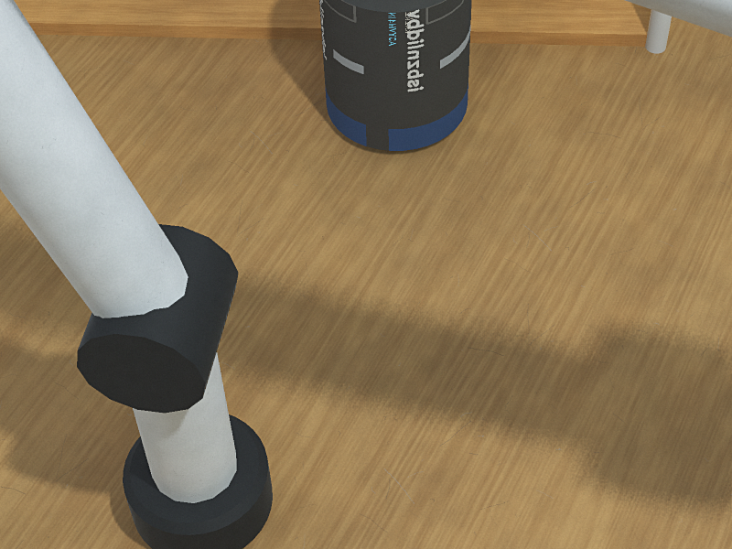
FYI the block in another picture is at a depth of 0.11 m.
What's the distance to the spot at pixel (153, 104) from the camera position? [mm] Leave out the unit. 851
